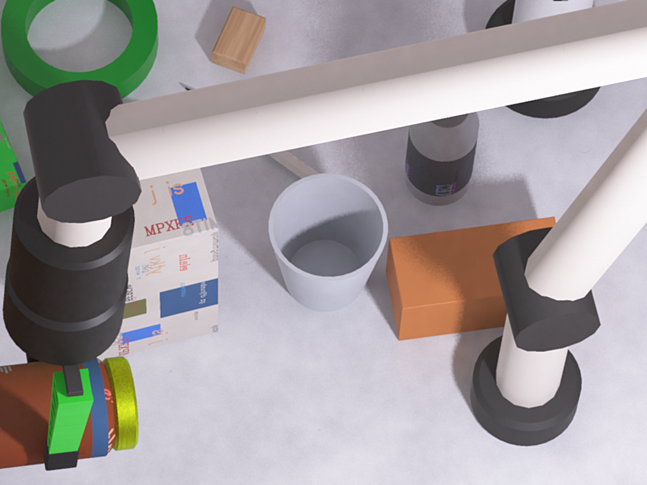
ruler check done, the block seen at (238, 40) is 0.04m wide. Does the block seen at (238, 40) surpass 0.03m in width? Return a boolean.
True
